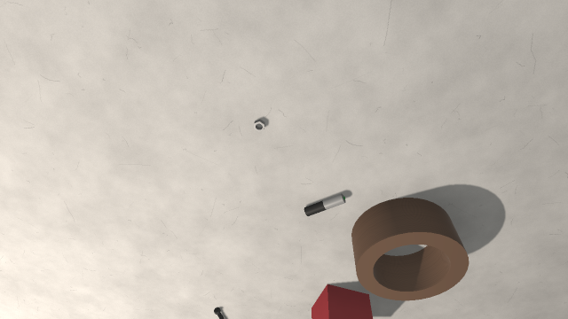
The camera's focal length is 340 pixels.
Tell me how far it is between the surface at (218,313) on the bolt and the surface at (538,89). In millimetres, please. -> 462
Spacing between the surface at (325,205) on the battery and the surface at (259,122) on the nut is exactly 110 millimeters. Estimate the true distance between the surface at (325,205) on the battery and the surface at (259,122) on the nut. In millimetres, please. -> 110
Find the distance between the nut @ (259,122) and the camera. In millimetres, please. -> 293
